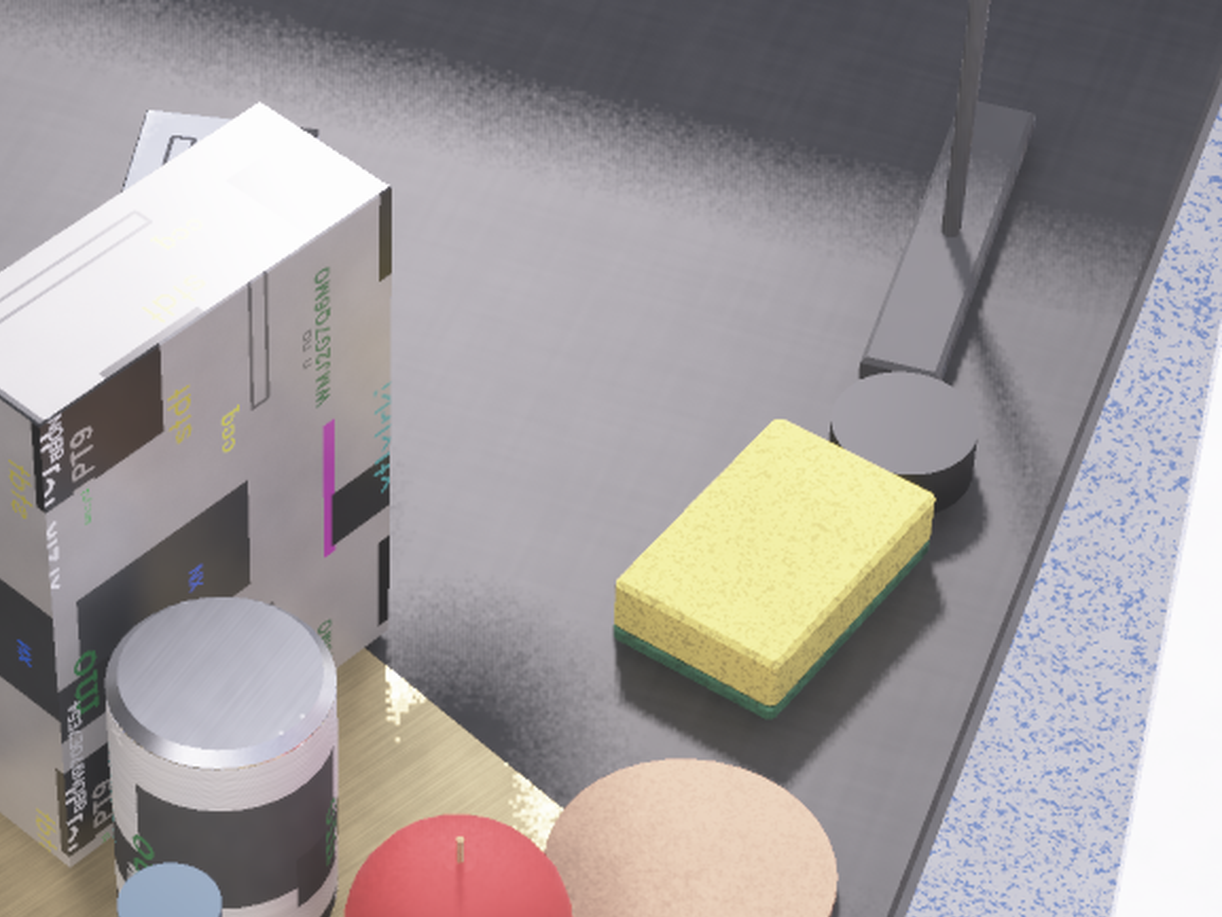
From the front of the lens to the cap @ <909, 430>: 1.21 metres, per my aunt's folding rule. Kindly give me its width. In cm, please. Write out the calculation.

Distance from the camera ≈ 121.0 cm (your figure)
Edges: (850, 387), (973, 469)
Size in pixels = √((973 − 850)² + (469 − 387)²) = 148 px
Focal length ≈ 4560 px
True size = distance from the camera × size in pixels ÷ focal length = 121.0 × 148 ÷ 4560 = 3.9 cm
